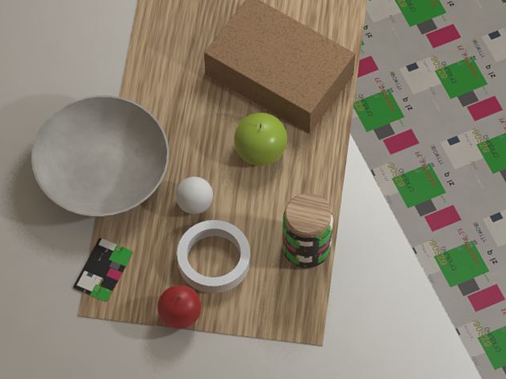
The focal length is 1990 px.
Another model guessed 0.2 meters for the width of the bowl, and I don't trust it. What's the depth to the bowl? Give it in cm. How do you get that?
Real size ~ 19.5 cm
Endpoints: (31, 156), (168, 156)
Size in pixels = 168 - 31 = 137 px
Depth = focal length * real size / size in pixels = 1990 * 19.5 / 137 = 283.2 cm
